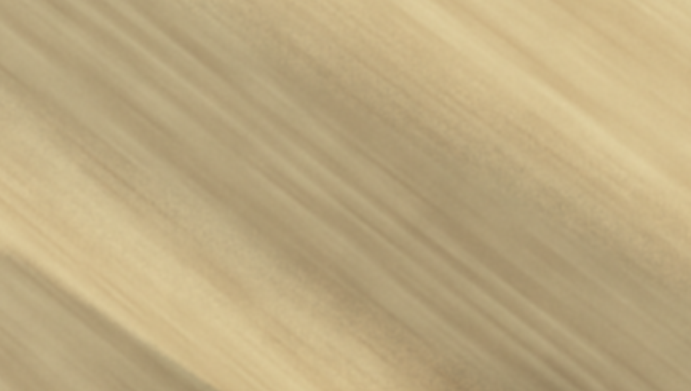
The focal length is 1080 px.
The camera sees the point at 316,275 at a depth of 25 centimetres.
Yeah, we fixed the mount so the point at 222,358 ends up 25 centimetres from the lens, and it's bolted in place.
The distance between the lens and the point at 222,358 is 25 centimetres.
